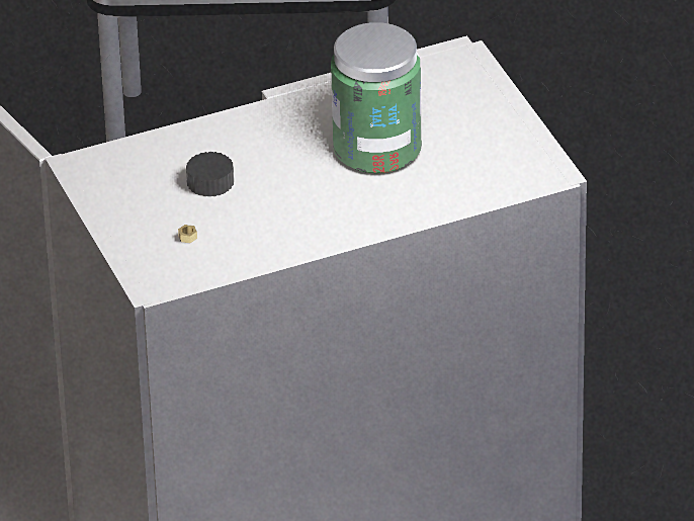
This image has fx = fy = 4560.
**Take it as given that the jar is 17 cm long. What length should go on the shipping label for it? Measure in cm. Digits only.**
17

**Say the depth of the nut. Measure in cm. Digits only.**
511

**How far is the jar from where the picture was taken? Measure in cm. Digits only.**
512

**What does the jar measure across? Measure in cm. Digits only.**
10

